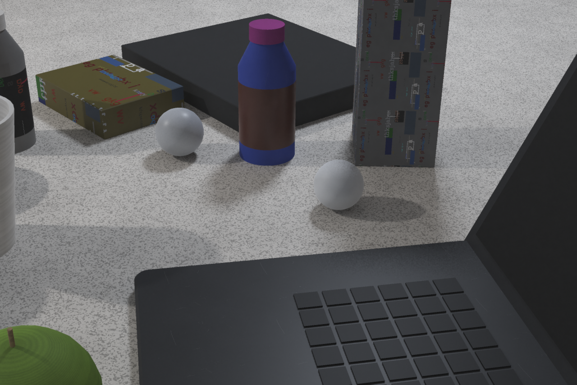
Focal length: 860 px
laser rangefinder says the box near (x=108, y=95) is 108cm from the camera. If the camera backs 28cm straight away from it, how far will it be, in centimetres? That comes to 136cm.
